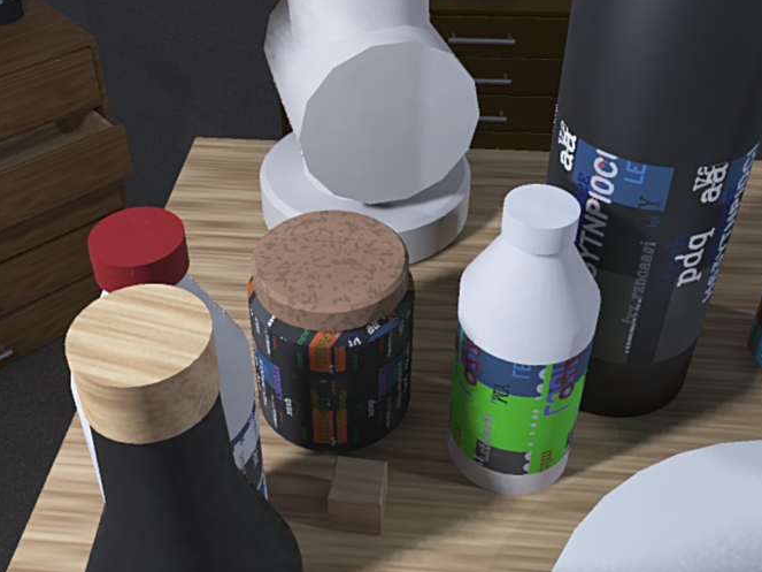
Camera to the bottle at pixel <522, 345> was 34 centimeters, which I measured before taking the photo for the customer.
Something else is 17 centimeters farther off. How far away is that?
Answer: 51 centimeters
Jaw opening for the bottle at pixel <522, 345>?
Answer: approximately 5 centimeters
